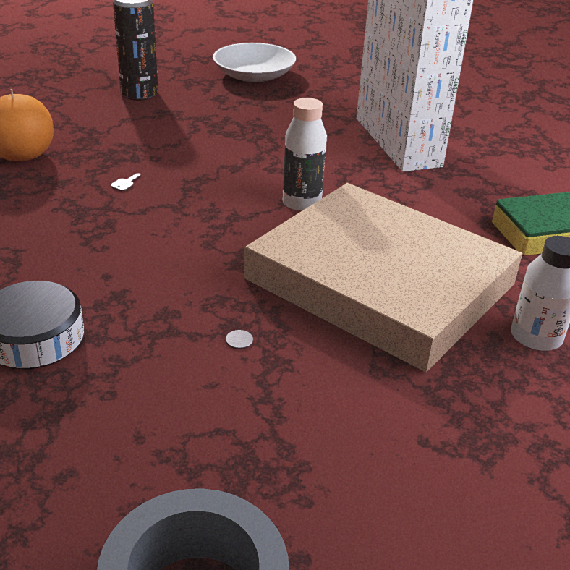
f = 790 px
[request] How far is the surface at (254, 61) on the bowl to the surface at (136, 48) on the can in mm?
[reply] 228 millimeters
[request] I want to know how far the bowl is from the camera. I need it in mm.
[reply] 1216 millimeters
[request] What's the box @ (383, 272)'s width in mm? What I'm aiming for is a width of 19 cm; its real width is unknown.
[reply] 208 millimeters
